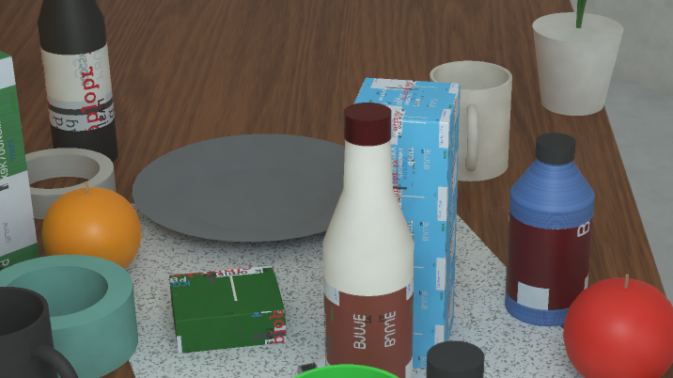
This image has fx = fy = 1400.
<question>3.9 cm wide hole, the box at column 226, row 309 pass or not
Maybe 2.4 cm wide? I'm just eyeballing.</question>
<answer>No.</answer>
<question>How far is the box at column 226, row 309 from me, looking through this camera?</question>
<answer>Approx. 105.7 cm.</answer>
